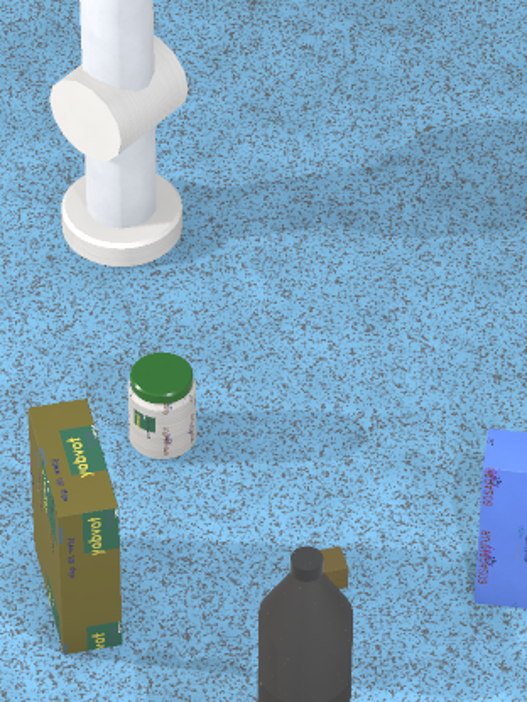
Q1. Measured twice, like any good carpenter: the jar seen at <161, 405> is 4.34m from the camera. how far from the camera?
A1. 4.34m

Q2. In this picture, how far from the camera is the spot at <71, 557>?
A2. roughly 4.11m

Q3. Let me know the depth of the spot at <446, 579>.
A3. roughly 4.28m

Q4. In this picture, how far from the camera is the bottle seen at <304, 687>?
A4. roughly 3.94m

